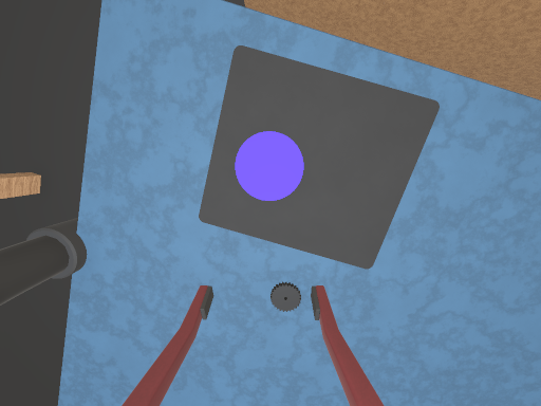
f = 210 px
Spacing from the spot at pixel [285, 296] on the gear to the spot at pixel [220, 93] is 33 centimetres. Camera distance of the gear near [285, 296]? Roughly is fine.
36 centimetres.
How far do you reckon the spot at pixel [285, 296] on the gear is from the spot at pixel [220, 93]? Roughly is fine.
33 centimetres.
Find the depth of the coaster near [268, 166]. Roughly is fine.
32 centimetres.
